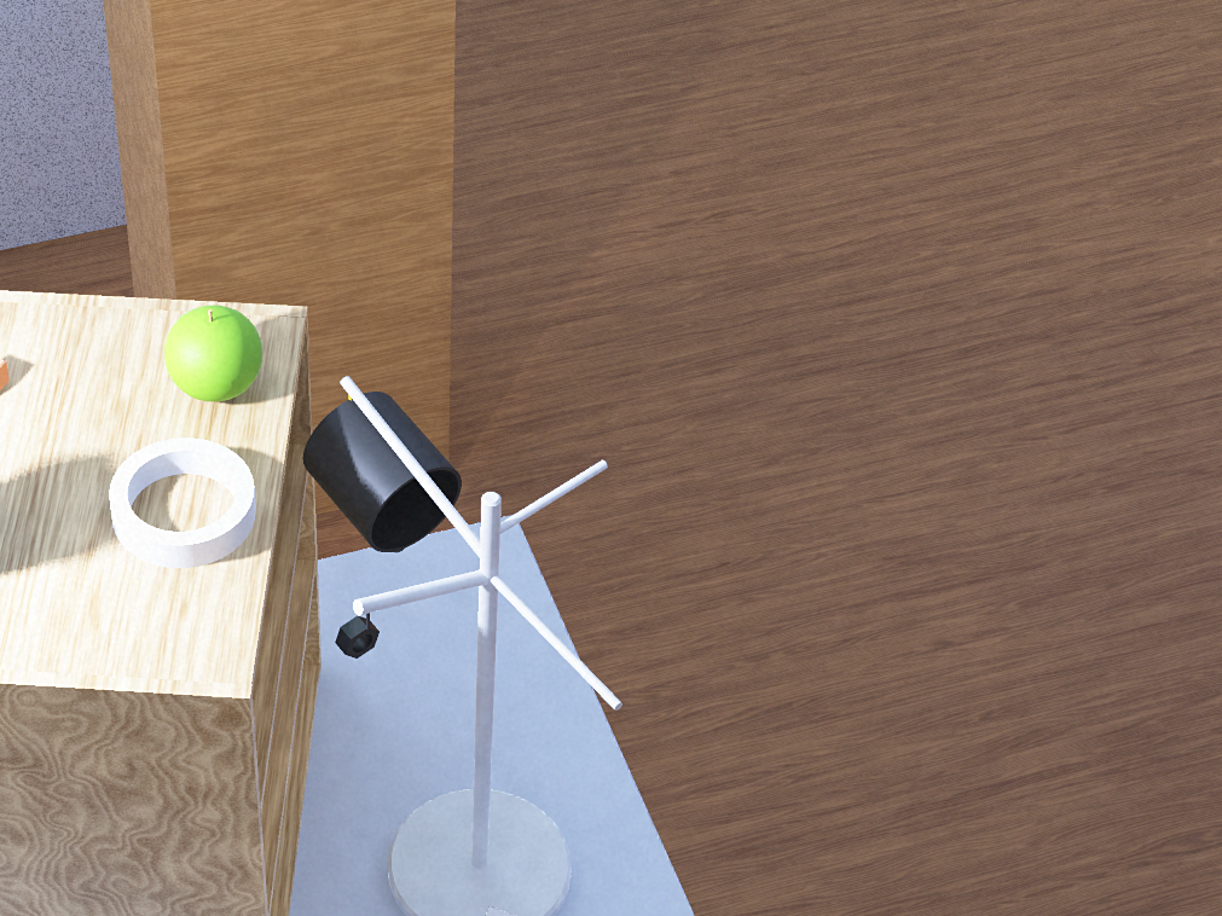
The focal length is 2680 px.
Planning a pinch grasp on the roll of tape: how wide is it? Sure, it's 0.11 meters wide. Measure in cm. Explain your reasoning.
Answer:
Physical span ≈ 11.0 cm (as stated)
No estimate is needed, so the answer is 11.0 cm.
